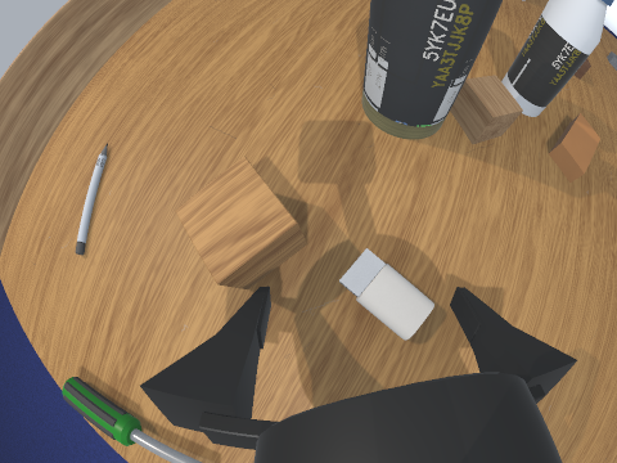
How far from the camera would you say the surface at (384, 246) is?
approximately 14.7 centimeters
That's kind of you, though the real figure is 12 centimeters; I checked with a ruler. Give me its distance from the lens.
12 centimeters
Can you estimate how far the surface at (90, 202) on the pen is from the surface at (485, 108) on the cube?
approximately 24.1 centimeters
